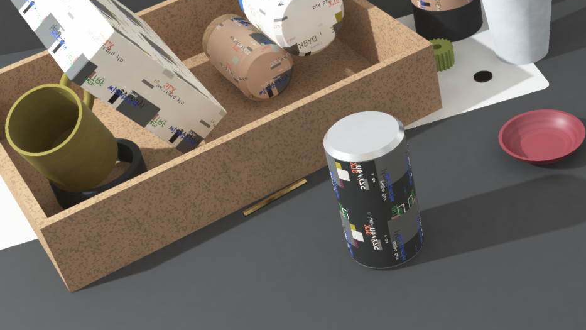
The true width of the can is 6.4 centimetres.
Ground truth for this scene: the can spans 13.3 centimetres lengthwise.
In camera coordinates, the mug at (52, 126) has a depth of 102.3 centimetres.
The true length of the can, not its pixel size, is 13.3 centimetres.
